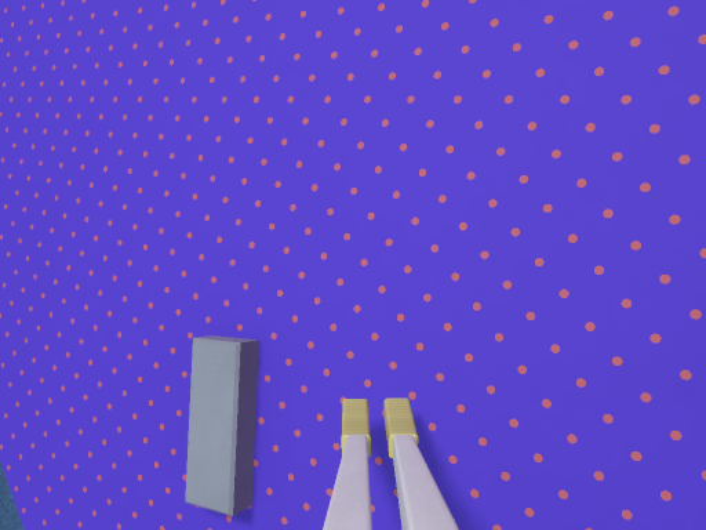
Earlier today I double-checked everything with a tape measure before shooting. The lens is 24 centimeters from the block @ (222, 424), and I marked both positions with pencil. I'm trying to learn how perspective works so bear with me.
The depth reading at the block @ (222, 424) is 24 centimeters.
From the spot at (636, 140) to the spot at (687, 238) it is 4 centimeters.
